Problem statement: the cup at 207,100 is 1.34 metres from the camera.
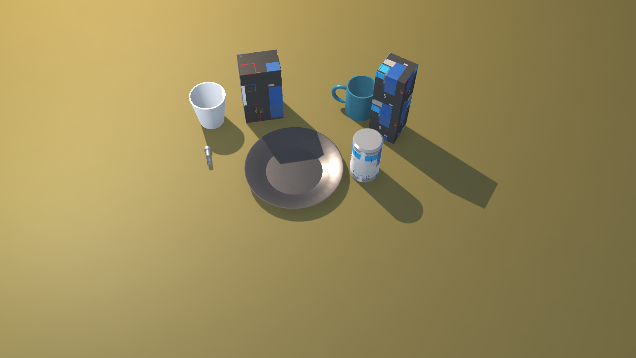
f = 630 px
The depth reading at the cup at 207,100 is 1.34 metres.
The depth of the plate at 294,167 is 1.28 metres.
